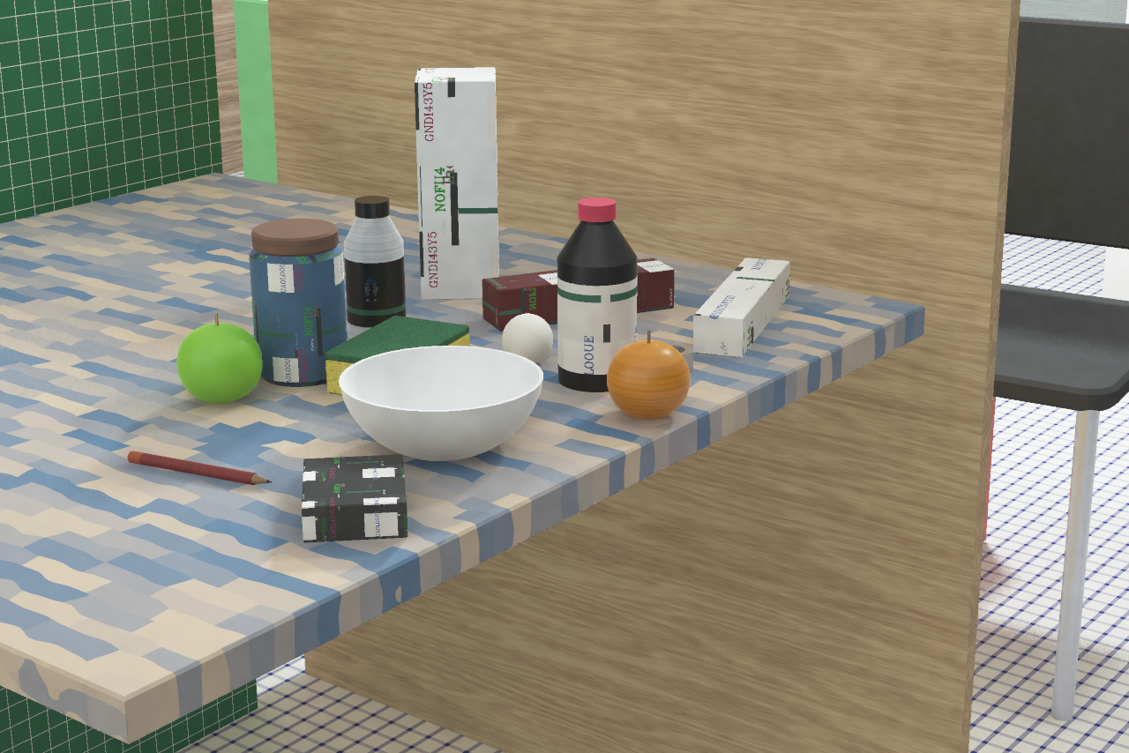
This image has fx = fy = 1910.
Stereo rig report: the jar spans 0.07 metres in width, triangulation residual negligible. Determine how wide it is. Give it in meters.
The stated value is 0.07 metres.
